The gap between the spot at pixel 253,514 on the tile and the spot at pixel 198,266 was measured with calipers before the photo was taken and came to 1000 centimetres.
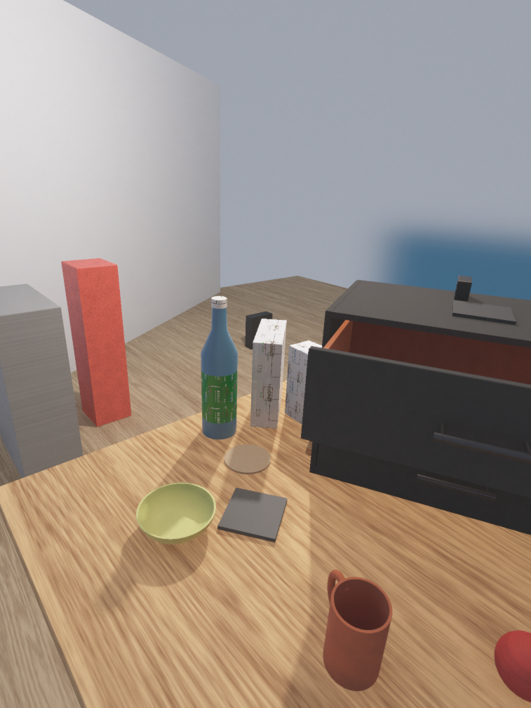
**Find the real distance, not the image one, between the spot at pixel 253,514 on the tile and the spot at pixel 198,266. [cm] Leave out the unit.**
1000

